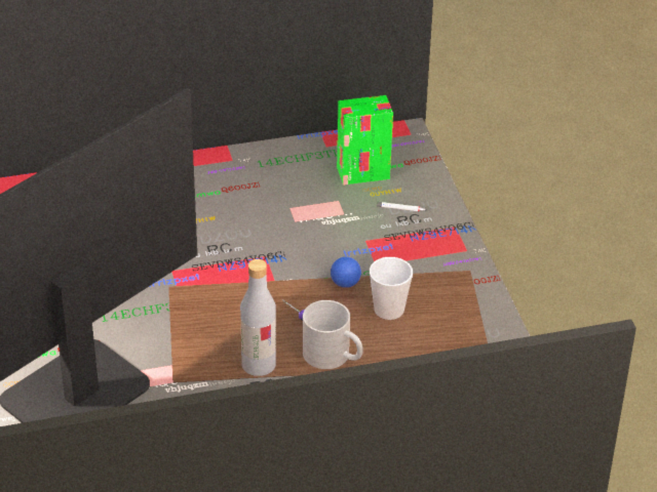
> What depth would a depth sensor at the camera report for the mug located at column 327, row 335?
3.05 m
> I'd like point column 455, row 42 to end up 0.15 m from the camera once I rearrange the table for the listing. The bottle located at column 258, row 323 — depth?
3 m
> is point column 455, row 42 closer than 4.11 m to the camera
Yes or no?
no
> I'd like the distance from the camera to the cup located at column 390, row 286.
3.13 m
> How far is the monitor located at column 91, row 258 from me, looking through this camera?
2.9 m
